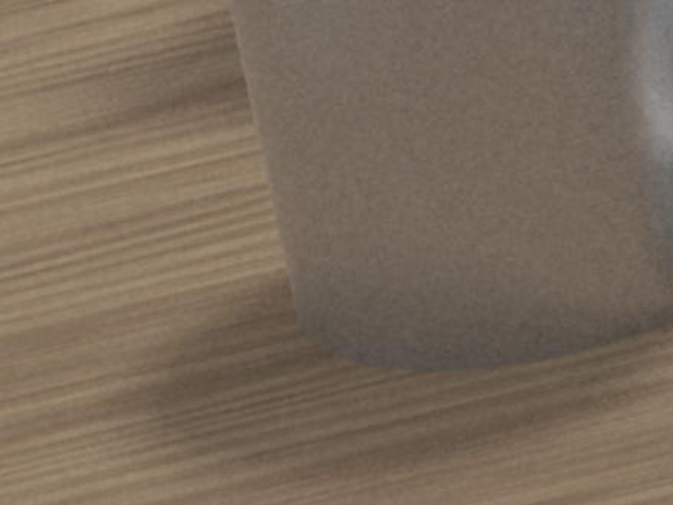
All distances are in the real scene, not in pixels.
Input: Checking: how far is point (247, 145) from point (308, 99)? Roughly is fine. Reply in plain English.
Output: The distance is about 12 centimeters.
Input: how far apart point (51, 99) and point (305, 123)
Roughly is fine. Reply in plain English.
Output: Roughly 17 centimeters.
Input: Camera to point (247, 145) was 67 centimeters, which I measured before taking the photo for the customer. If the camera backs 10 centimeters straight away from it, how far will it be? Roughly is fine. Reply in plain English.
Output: Going by the figure you gave, it's 77 centimeters.
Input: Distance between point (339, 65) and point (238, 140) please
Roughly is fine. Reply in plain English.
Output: Straight line: 14 centimeters.
